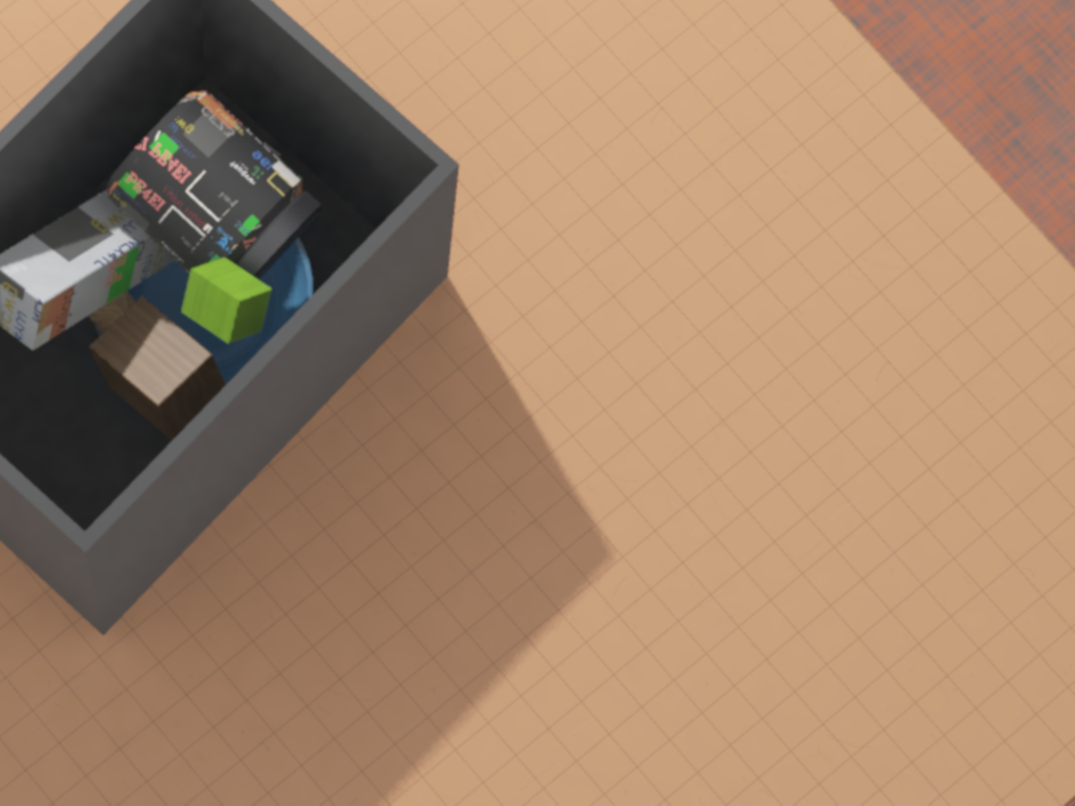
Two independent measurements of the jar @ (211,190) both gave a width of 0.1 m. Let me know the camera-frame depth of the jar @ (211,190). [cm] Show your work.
True span = 10.0 cm (as stated)
Opposite edges: (147, 136), (279, 257)
Span in the image = √((279 - 147)² + (257 - 136)²) = 179 px
Focal length ≈ 4530 px
Distance = focal length · true span / span in the image = 4530 · 10.0 / 179 = 253.1 cm
